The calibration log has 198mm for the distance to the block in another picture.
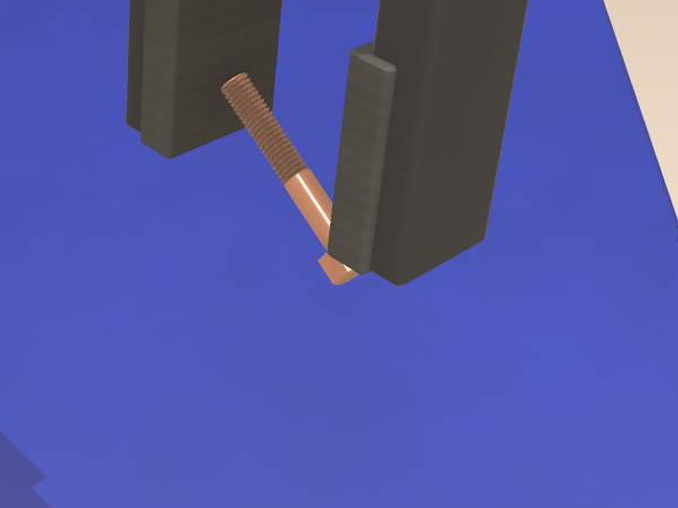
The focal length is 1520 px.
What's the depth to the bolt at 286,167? Relative to the camera, the bolt at 286,167 sits at a depth of 234mm.
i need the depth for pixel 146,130 The z-distance from the camera to pixel 146,130 is 239mm.
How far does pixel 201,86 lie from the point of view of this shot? Measured from the camera, pixel 201,86 is 235mm away.
